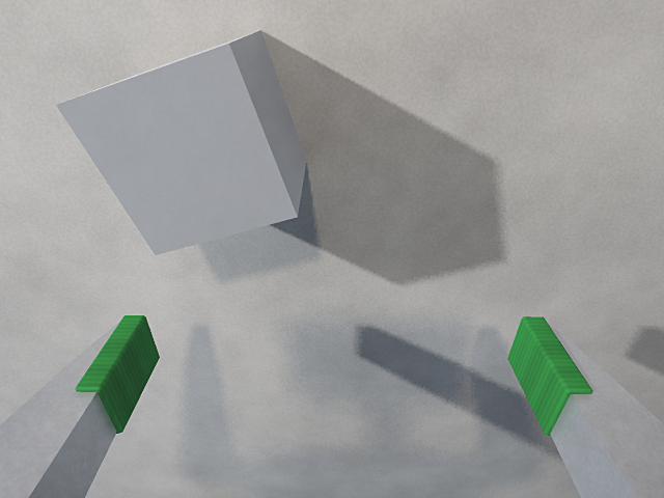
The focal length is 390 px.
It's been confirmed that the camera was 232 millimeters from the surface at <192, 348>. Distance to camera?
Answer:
232 millimeters
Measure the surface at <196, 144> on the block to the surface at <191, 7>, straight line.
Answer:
~63 millimeters
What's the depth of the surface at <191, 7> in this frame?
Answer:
~138 millimeters
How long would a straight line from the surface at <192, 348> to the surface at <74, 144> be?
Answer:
~127 millimeters
